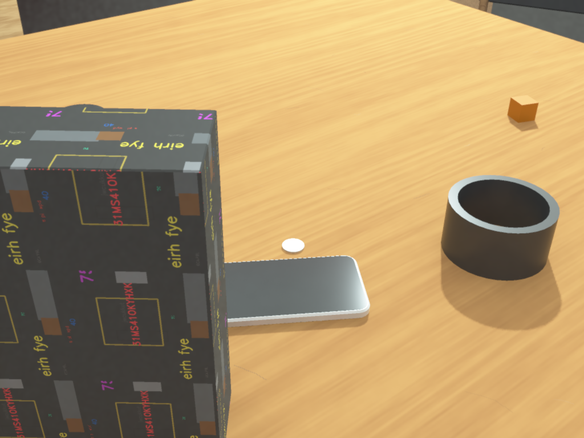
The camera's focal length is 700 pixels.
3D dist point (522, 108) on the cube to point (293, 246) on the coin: 37 centimeters
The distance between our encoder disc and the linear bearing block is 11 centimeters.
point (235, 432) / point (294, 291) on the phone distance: 14 centimeters
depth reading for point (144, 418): 40 centimeters
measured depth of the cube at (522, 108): 82 centimeters
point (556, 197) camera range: 69 centimeters
